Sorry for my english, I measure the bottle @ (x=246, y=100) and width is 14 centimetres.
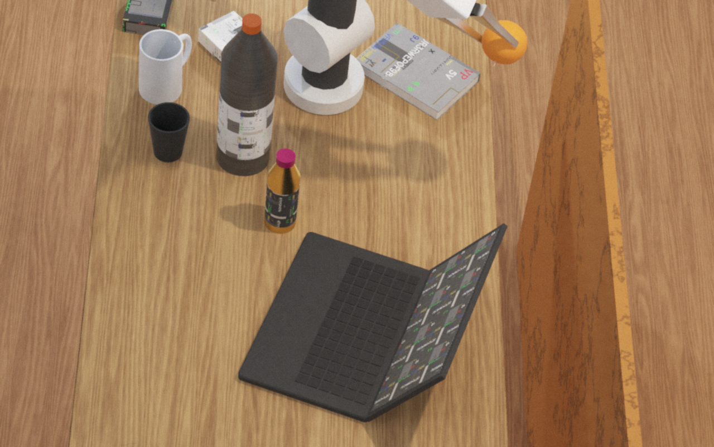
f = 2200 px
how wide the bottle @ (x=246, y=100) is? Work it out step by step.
True size = 14.0 cm (as stated)
Answer: 14.0 cm
